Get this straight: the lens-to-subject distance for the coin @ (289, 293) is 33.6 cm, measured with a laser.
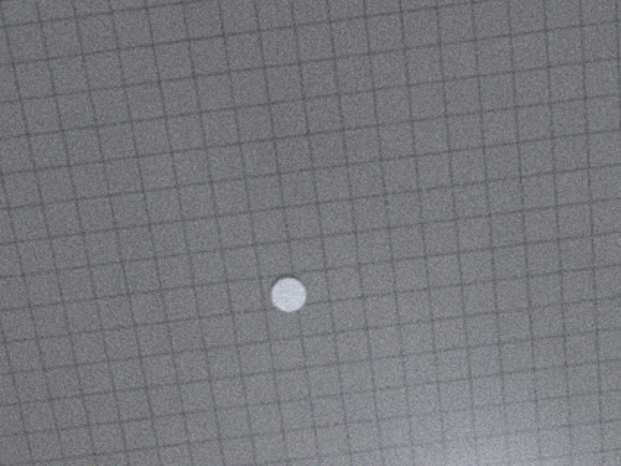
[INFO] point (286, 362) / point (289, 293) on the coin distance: 4 cm
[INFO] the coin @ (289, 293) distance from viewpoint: 33.6 cm
